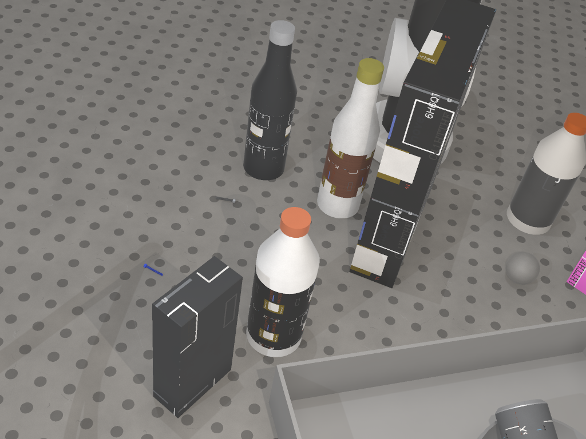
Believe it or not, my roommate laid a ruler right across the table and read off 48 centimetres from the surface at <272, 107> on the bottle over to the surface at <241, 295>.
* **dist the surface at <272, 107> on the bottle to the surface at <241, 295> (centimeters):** 48
